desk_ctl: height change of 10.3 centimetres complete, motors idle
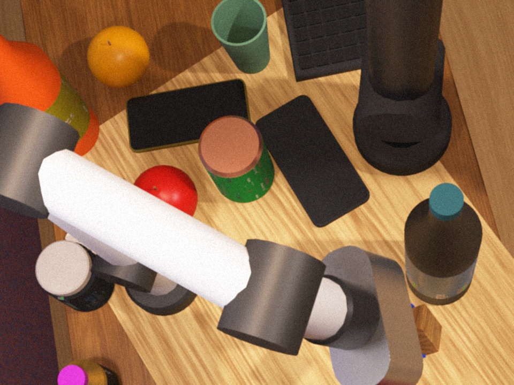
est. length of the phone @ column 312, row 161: 15.9 centimetres.
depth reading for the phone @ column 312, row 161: 123.7 centimetres.
